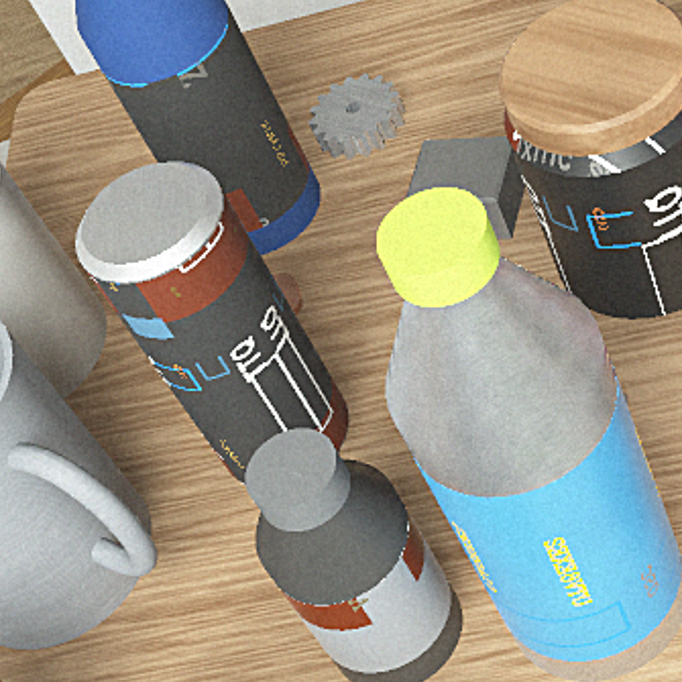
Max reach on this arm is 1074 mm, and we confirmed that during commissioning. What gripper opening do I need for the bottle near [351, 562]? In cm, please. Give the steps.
Distance from the camera ~ 55.1 cm
Endpoints: (287, 599), (409, 518)
Span in pixels = sqrt((409 - 287)**2 + (599 - 518)**2) = 146 px
Focal length ~ 1710 px
Actual span = distance from the camera * span in pixels / focal length = 55.1 * 146 / 1710 = 4.7 cm
